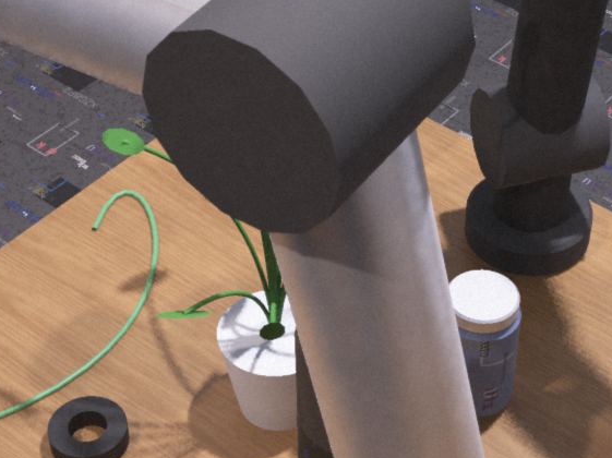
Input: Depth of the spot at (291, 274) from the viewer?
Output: 722 mm
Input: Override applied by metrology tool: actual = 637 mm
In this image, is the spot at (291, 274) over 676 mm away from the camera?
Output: no
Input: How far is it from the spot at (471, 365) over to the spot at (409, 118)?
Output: 525 mm
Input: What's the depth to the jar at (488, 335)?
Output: 1074 mm
